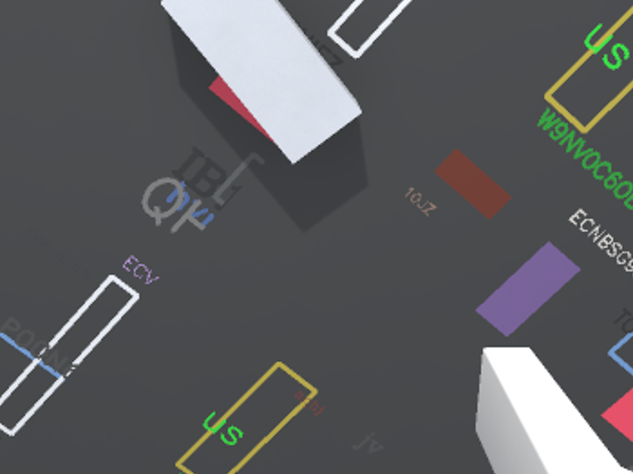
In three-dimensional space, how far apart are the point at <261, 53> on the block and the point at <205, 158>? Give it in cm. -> 6 cm
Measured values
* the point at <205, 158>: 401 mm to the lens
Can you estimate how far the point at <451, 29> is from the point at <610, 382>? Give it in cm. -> 19.4 cm
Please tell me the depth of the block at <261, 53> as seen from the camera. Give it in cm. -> 36.5 cm
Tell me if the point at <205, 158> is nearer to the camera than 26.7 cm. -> No
